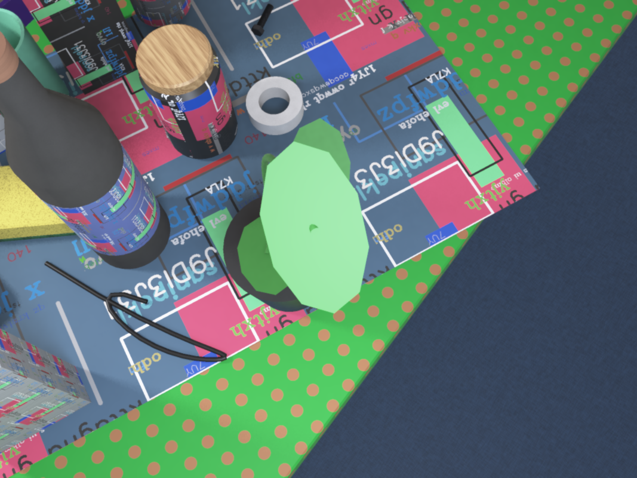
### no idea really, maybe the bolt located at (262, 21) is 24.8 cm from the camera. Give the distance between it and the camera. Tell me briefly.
77.5 cm or so.

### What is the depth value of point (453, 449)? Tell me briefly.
142.3 cm from the camera.

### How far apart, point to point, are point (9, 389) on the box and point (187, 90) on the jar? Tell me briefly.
roughly 27.7 cm

